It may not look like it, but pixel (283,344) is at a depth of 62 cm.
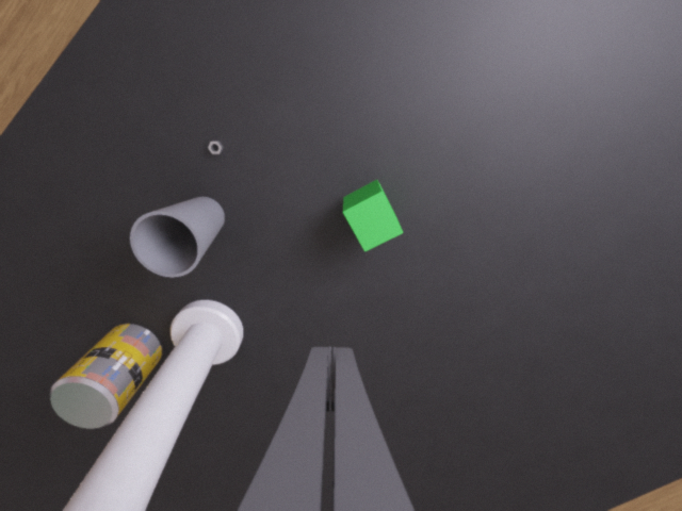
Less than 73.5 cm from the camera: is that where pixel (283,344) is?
yes
